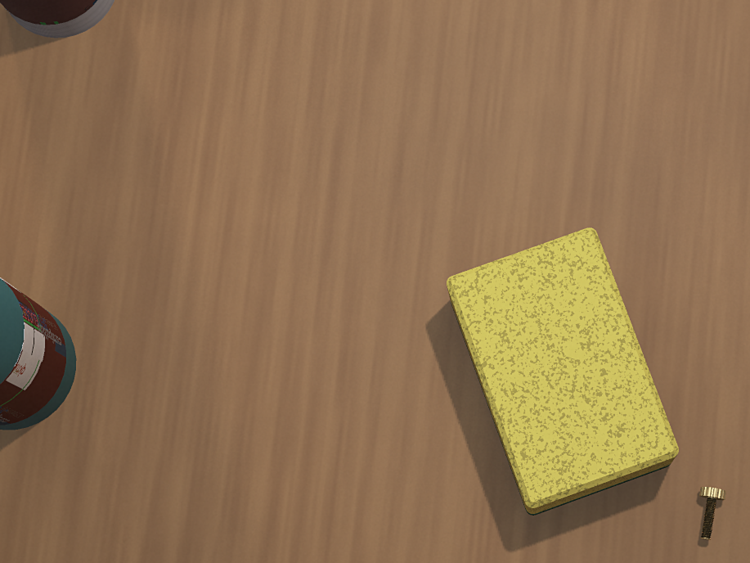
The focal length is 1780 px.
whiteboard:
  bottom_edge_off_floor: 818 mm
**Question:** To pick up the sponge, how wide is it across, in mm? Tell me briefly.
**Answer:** The width across the sponge works out to 58 mm.

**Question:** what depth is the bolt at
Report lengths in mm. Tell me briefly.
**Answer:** Along the camera's viewing axis, the bolt is 661 mm out.

